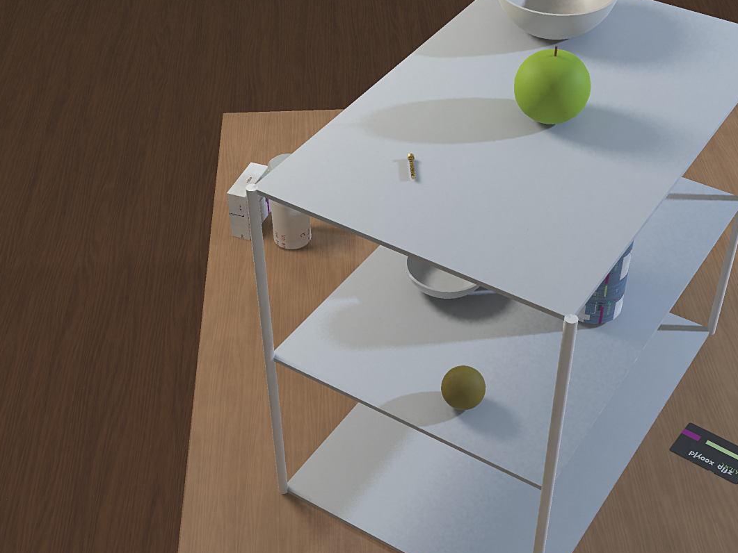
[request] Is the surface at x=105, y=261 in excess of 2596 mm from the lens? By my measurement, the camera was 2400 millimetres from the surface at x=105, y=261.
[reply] no
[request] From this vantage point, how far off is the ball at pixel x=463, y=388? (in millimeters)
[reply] about 960 mm
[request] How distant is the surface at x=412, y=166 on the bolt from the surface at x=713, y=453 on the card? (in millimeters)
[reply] about 496 mm
